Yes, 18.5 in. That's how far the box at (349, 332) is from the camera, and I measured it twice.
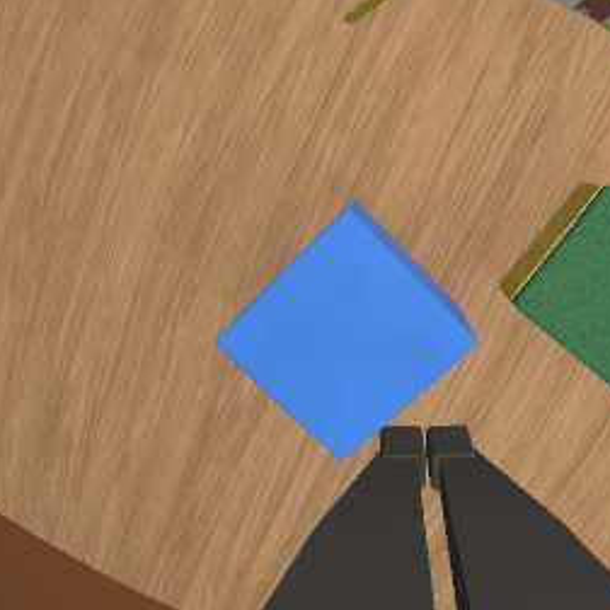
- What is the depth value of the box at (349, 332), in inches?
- 18.5 in
